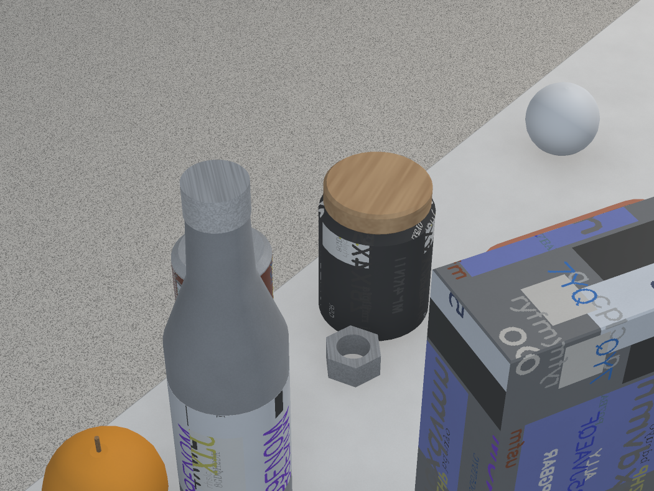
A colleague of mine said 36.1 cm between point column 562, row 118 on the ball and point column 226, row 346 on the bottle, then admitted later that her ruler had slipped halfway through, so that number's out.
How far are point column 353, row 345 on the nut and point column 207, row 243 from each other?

roughly 25.3 cm

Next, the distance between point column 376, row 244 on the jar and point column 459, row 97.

roughly 139.5 cm

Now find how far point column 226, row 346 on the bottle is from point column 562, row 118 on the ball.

roughly 42.2 cm

